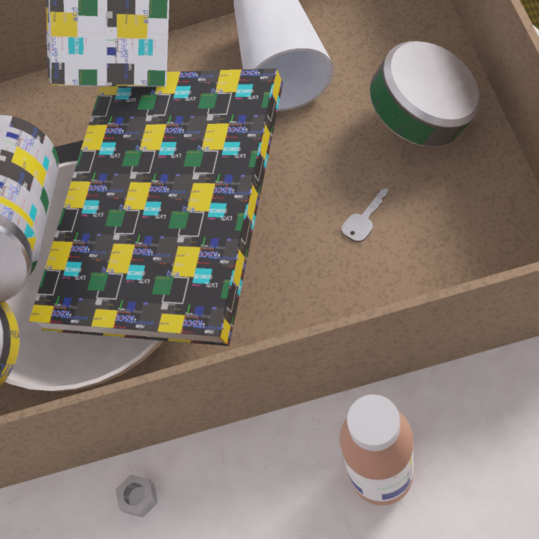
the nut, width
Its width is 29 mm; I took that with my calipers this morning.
29 mm
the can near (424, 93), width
approx. 83 mm
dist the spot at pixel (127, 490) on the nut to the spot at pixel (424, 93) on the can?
approx. 379 mm
